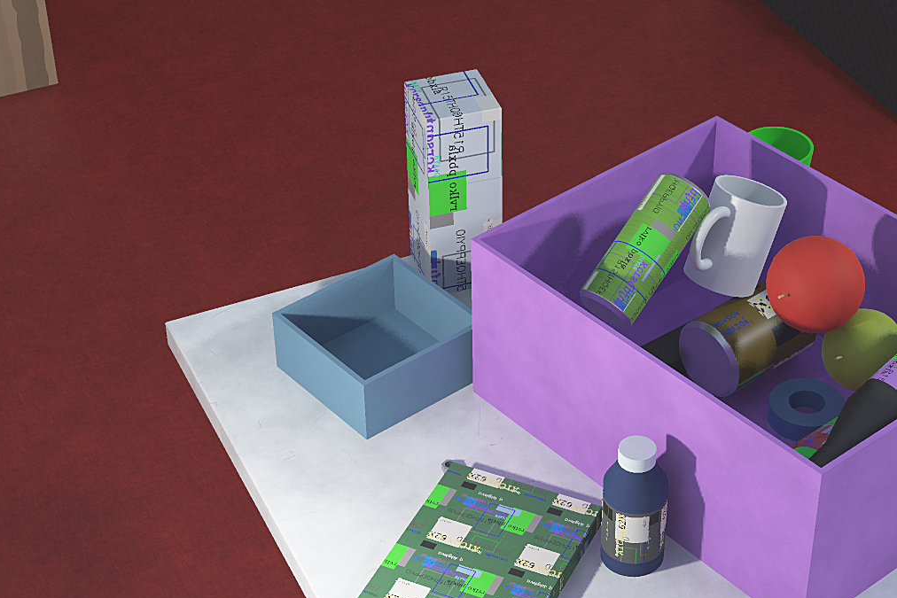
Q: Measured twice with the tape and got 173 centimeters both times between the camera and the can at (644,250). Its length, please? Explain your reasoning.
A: Depth = 173.0 cm (given)
Edges: (599, 316), (691, 183)
Span in pixels = √((691 − 599)² + (316 − 183)²) = 162 px
Focal length ≈ 2020 px
True span = depth × span in pixels ÷ focal length = 173.0 × 162 ÷ 2020 = 13.9 cm
